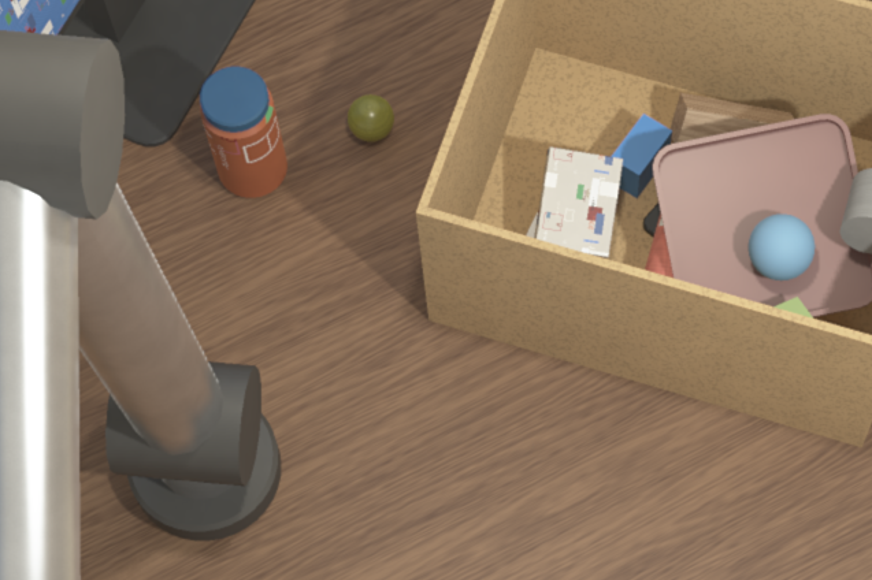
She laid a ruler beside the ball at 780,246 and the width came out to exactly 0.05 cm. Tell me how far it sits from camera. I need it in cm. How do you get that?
0.05 cm can't be right, so I'll go by the picture.
Actual size ≈ 5.4 cm
Edge pixels: (749, 246), (813, 246)
Size in the image = 813 - 749 = 64 px
Focal length ≈ 2210 px
Distance = focal length × actual size / size in the image = 2210 × 5.4 / 64 = 186.5 cm
